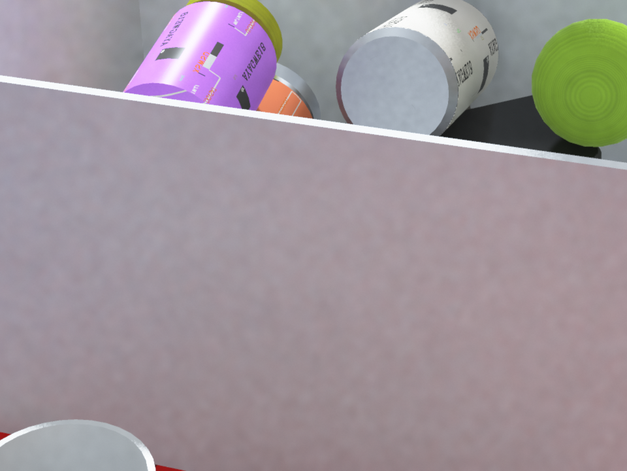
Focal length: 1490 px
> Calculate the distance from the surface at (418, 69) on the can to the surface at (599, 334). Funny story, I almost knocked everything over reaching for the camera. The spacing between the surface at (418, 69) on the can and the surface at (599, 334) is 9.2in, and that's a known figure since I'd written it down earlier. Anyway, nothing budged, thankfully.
9.2in.
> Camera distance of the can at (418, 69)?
39.4in.
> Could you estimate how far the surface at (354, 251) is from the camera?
35.3in.
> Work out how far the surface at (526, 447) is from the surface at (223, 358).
8in.
